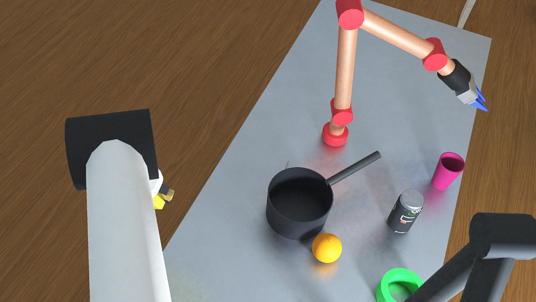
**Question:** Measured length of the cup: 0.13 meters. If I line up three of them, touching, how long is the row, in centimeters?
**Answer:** 39 cm

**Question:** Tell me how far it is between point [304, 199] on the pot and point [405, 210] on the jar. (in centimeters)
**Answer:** ~32 cm

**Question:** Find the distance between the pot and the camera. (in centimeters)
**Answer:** ~160 cm

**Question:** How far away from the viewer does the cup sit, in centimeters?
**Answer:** ~160 cm

